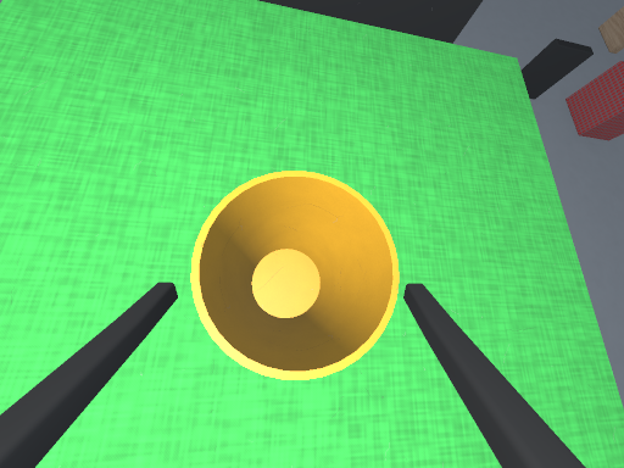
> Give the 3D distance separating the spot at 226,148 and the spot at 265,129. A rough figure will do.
Roughly 4 centimeters
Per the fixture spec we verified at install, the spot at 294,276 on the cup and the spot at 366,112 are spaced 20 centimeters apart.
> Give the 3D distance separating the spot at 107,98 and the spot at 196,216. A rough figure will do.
Roughly 14 centimeters
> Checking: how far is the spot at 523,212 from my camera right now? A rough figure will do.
Roughly 26 centimeters
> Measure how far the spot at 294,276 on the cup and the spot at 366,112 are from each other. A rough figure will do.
20 centimeters
